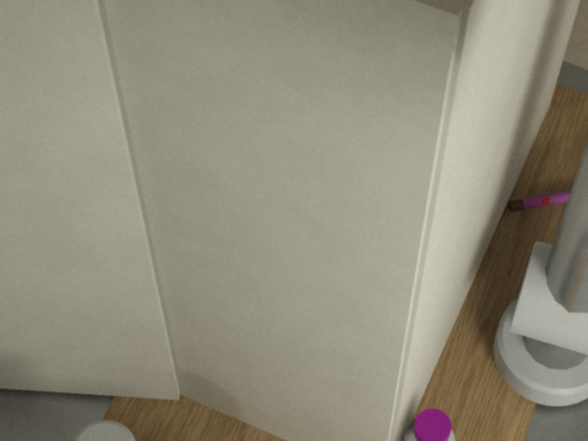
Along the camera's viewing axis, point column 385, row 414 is 101.8 cm out.
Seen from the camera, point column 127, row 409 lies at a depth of 118.6 cm.
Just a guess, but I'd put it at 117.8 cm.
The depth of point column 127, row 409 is 118.6 cm.
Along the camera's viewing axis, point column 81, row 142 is 82.1 cm out.
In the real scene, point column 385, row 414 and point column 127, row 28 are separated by 42.7 cm, point to point.
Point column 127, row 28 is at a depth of 71.8 cm.
